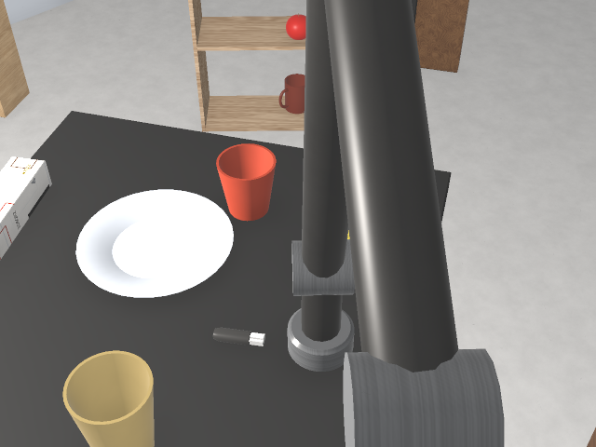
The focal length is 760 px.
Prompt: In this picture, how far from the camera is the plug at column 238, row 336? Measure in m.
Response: 0.815 m

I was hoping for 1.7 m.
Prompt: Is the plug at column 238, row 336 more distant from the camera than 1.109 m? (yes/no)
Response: No

